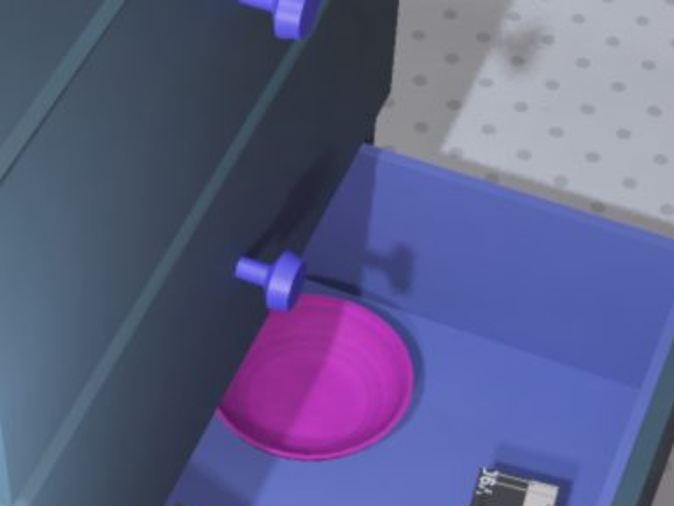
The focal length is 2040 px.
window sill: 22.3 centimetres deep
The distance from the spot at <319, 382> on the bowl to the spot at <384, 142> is 21.6 centimetres.
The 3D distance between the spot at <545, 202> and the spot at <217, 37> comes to 37.5 centimetres.
